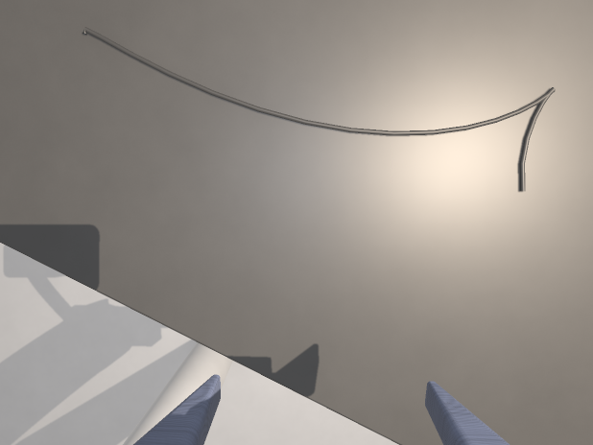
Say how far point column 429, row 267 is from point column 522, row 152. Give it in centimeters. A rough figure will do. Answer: 10 cm
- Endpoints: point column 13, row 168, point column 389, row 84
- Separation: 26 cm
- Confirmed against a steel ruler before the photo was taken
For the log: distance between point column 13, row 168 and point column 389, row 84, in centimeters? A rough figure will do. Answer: 26 cm
